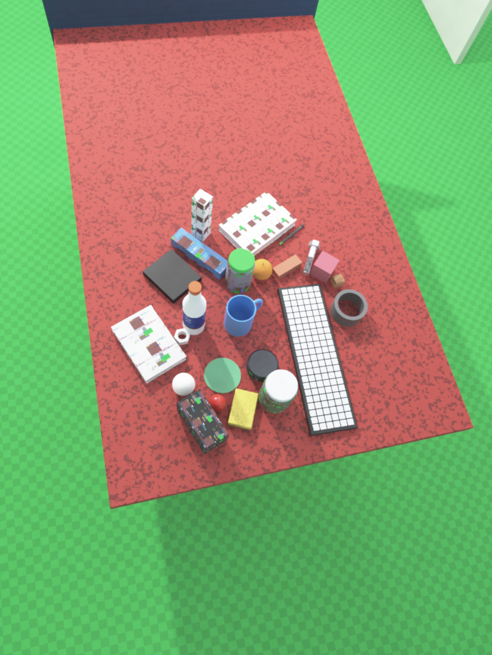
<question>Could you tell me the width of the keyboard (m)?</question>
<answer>0.13</answer>
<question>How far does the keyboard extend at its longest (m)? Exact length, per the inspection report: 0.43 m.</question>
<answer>0.43</answer>
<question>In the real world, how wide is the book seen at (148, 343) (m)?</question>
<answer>0.12</answer>
